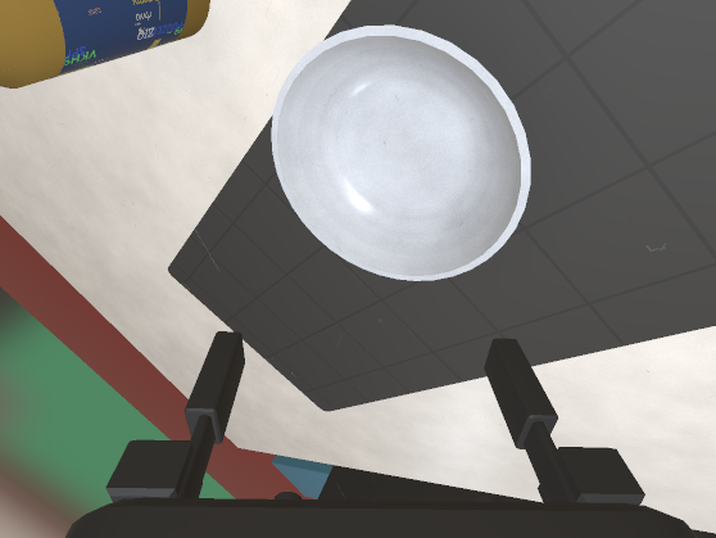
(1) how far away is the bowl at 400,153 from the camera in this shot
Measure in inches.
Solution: The camera depth at the bowl at 400,153 is 7 inches.
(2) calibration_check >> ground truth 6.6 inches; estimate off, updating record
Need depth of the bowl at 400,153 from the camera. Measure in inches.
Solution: The distance from the camera to the bowl at 400,153 is 6.6 inches.
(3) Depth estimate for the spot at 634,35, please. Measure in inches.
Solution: Seen from the camera, the spot at 634,35 lies at a depth of 4.6 inches.
